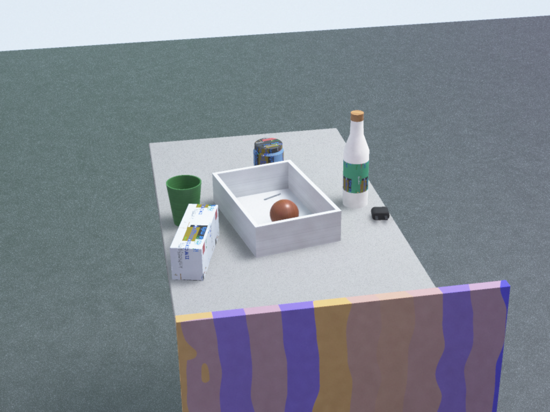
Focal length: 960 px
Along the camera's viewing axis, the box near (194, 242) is 6ft out.
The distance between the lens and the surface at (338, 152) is 8ft.
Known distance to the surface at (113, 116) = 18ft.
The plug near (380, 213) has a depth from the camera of 7ft.
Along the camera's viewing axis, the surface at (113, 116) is 18ft out.
